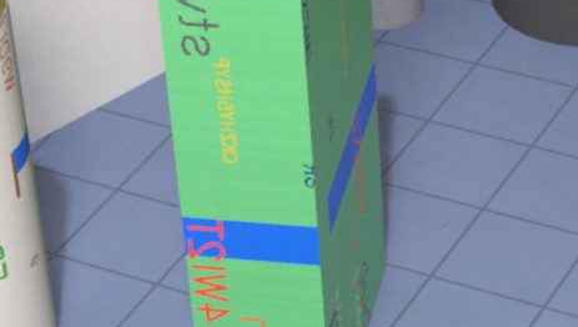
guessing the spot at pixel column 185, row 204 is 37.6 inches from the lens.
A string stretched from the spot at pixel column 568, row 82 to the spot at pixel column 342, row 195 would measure 7.6 inches.
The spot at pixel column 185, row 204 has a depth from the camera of 28.4 inches.
